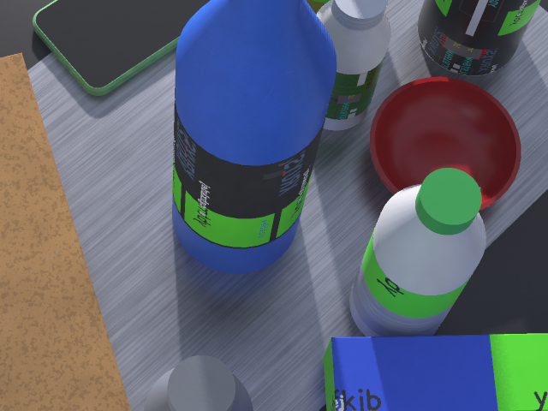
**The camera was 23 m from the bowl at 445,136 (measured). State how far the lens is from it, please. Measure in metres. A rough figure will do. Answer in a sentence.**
Roughly 0.82 m. The 23 m figure must have the wrong number or unit.

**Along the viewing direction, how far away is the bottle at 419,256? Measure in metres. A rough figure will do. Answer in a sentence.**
The depth is 0.65 m.

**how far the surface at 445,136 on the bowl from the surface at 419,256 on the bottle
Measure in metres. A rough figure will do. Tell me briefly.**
~0.18 m

